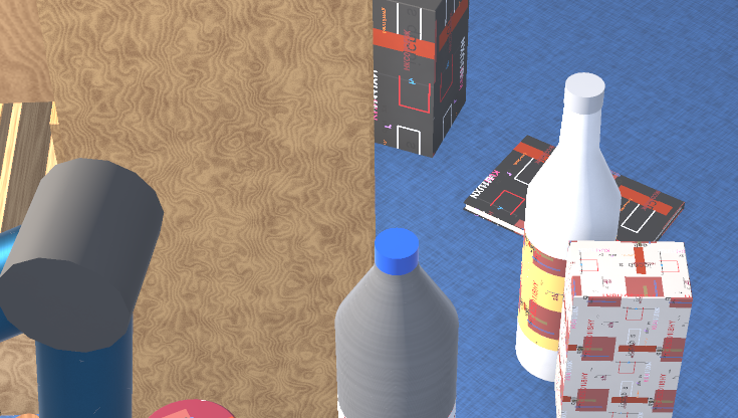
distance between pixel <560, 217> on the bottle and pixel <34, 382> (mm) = 453
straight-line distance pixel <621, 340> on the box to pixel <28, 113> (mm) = 595
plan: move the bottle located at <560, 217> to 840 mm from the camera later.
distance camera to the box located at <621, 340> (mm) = 1299
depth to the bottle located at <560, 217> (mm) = 1305
